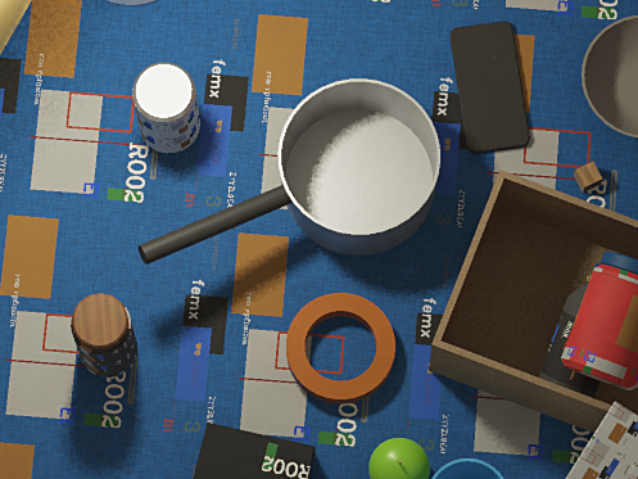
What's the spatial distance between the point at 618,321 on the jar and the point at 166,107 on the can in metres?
0.52 metres
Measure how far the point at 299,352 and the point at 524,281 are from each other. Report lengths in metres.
0.25 metres
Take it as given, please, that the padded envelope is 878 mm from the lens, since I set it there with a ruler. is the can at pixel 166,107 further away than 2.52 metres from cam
yes
